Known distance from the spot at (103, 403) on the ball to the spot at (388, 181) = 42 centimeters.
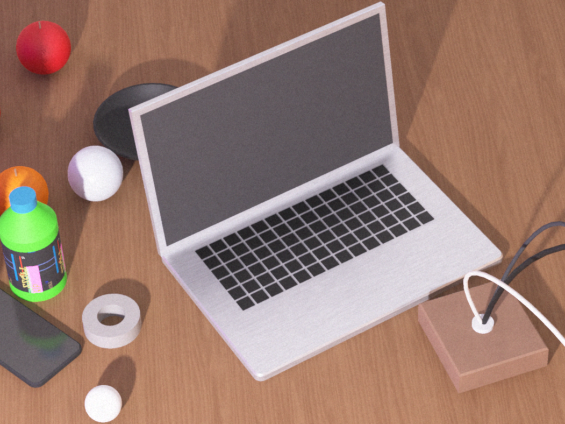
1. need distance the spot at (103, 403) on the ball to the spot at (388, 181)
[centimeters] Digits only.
42
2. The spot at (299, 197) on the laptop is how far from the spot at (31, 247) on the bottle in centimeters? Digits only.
30
